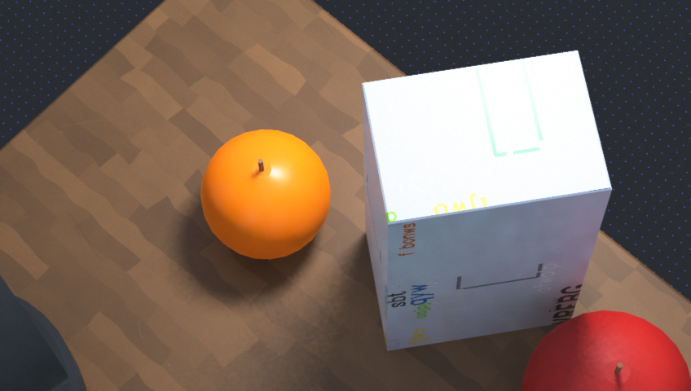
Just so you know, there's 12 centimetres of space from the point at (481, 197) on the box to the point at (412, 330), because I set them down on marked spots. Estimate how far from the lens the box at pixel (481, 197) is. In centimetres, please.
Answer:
about 57.3 centimetres
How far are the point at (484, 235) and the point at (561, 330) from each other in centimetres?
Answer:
about 7.5 centimetres
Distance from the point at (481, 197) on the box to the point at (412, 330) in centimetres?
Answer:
12 centimetres
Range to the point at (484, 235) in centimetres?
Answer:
about 59.5 centimetres
